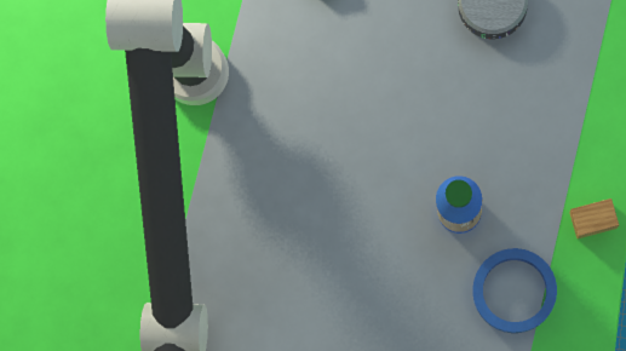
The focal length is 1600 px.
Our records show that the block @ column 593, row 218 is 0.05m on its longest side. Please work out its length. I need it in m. 0.05
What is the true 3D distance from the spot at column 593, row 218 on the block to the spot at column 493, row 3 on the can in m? 0.28
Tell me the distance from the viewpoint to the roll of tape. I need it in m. 1.84
